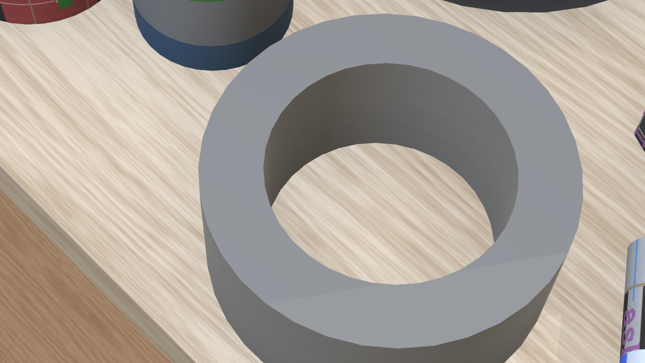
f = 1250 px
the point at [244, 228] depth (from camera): 0.361 metres.
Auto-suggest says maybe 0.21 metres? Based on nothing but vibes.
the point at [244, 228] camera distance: 0.361 metres.
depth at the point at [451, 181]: 0.426 metres.
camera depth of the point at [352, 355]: 0.353 metres.
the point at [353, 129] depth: 0.423 metres.
